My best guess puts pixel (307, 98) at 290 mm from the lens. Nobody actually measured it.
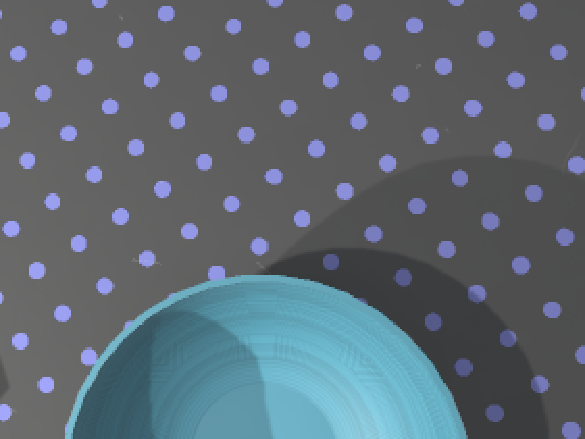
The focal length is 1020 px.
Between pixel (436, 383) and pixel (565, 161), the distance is 135 mm.
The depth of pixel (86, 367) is 491 mm.
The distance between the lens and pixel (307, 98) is 500 mm.
